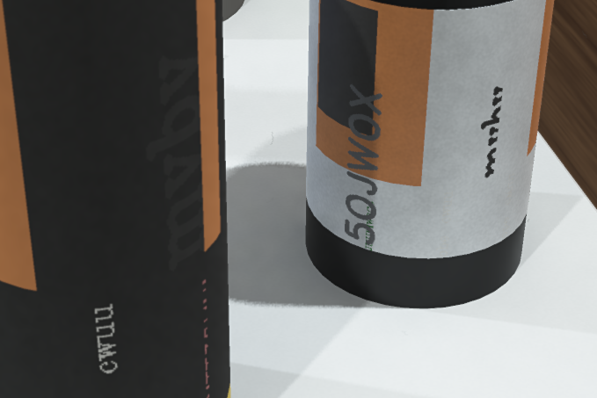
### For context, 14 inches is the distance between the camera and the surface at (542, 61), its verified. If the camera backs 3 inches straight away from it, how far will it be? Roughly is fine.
It works out to 17 inches.

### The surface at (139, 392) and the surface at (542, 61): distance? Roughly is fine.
5 inches

